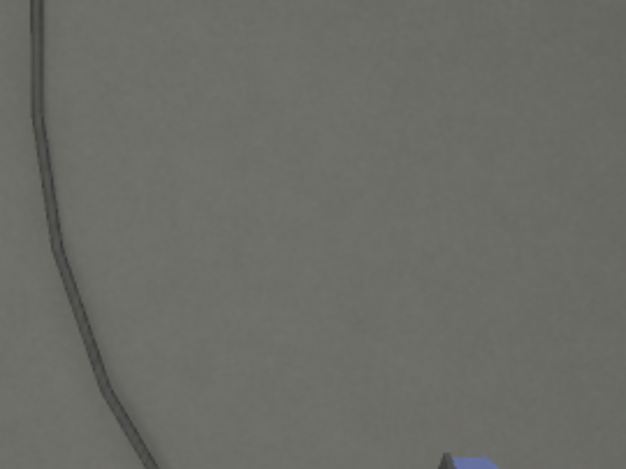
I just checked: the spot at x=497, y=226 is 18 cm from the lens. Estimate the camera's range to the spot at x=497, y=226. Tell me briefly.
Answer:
18 cm from the camera.
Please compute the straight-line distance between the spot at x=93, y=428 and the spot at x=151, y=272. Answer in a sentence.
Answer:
I get 3.6 cm.
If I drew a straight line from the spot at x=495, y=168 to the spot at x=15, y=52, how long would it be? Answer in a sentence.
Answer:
I get 11.1 cm.
